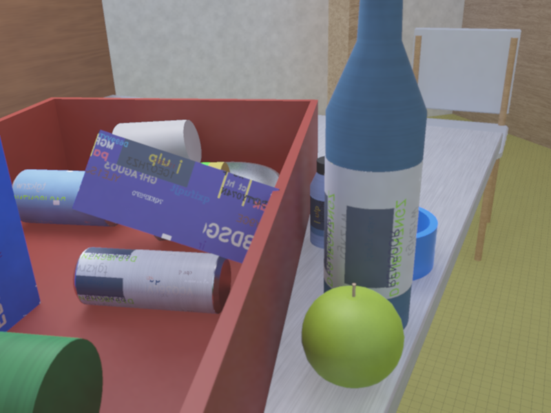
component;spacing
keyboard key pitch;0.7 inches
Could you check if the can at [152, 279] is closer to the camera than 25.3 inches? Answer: yes
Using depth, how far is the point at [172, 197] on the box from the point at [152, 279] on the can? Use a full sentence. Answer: Measured in 3D, the distance from the point at [172, 197] on the box to the point at [152, 279] on the can is 3.1 inches.
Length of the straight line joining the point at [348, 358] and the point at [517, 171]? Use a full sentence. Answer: Measured point to point, the point at [348, 358] and the point at [517, 171] are 118.8 inches apart.
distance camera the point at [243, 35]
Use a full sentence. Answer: The camera is separated from the point at [243, 35] by 136.3 inches.
